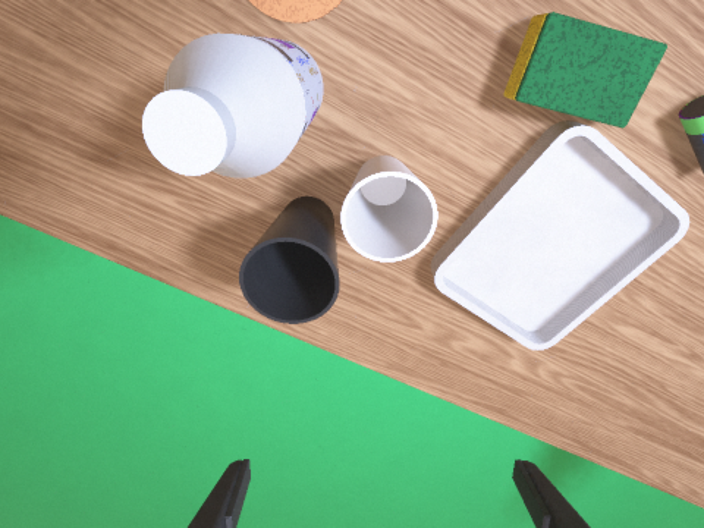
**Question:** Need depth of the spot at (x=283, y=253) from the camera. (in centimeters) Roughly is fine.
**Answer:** approx. 35 cm

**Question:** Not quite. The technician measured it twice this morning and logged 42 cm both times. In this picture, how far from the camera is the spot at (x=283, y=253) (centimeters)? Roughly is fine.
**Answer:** 42 cm

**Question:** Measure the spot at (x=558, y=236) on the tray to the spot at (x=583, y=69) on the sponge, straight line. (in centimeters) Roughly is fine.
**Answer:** approx. 18 cm

